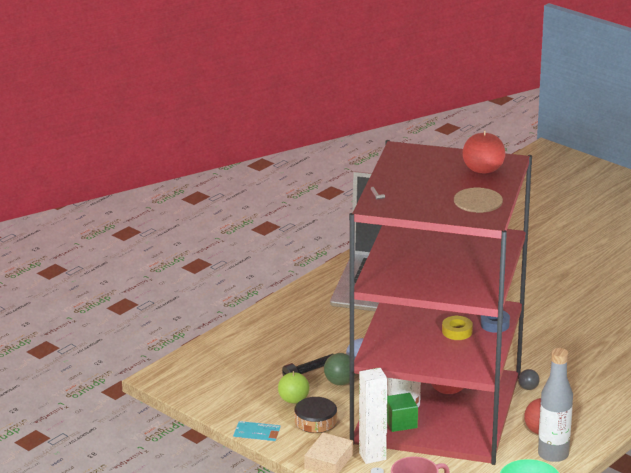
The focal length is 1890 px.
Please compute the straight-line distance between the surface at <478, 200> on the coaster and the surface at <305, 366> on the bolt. approximately 2 feet
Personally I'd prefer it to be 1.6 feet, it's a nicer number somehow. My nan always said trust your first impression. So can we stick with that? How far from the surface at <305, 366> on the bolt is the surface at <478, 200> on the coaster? approximately 2 feet
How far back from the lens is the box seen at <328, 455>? approximately 11.8 feet
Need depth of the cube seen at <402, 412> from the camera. approximately 12.1 feet
